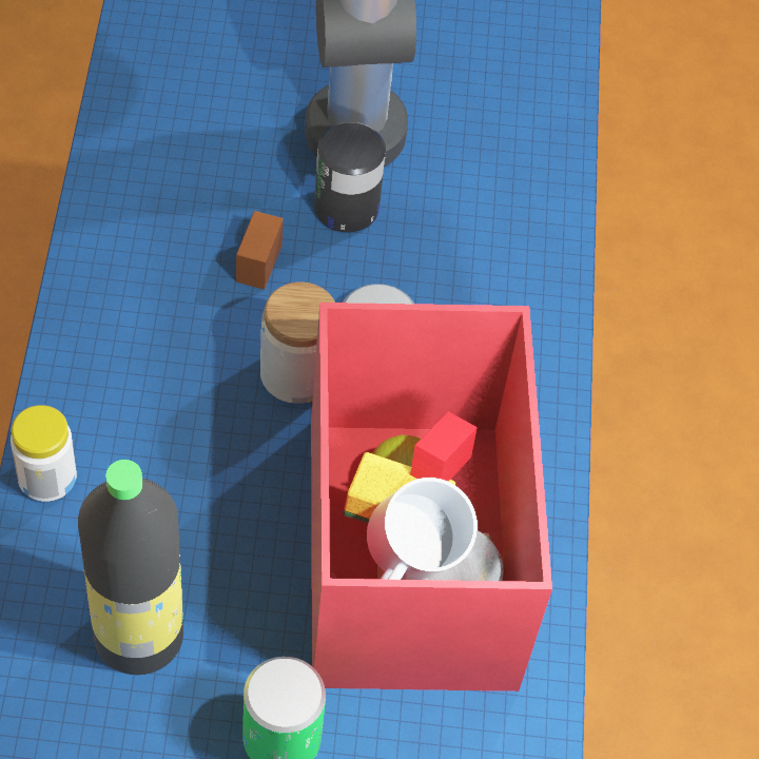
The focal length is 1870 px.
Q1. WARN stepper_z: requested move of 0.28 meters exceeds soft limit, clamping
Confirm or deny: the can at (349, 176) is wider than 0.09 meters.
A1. no

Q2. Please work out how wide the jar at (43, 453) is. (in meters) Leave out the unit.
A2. 0.06

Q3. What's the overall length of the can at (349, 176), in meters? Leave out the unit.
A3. 0.12

